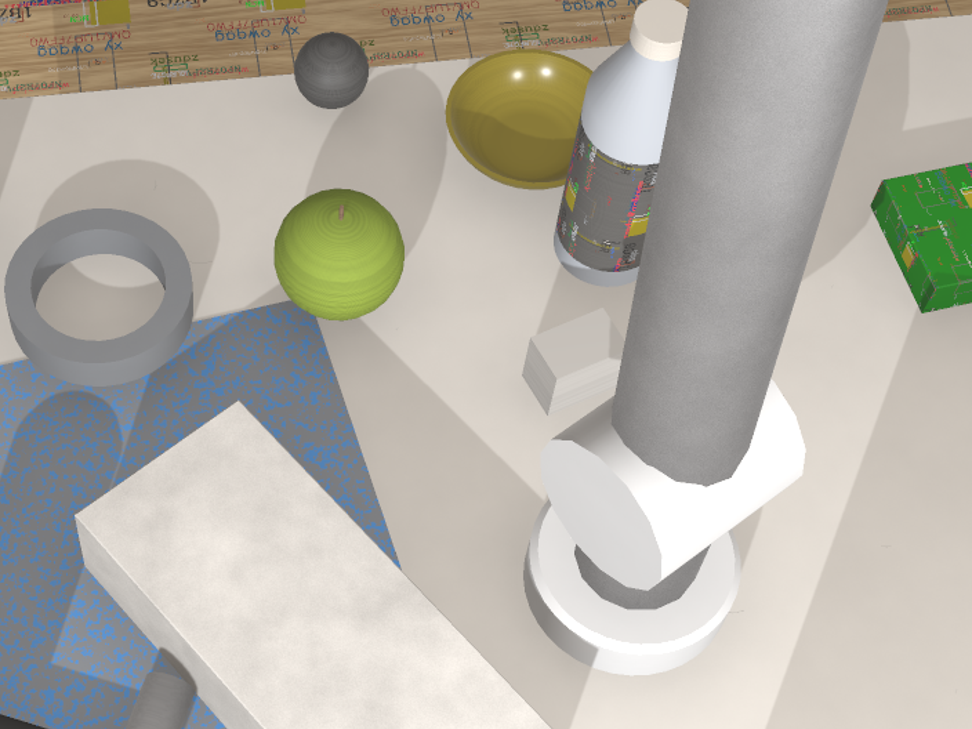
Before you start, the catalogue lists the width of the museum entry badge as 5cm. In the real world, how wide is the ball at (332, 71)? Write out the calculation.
Depth ≈ 111.8 cm
Edges: (294, 70), (367, 70)
Apparent size = 367 − 294 = 73 px
Focal length ≈ 1880 px
Real size = depth × apparent size / focal length = 111.8 × 73 / 1880 = 4.3 cm
